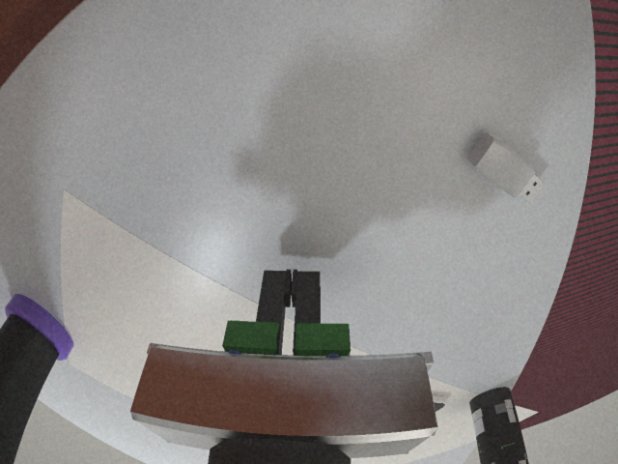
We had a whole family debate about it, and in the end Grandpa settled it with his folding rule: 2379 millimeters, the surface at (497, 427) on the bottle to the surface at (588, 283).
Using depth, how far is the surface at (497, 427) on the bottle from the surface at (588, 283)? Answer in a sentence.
It comes to 2379 millimeters.
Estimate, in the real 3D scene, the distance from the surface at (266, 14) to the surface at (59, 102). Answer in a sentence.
It comes to 136 millimeters.
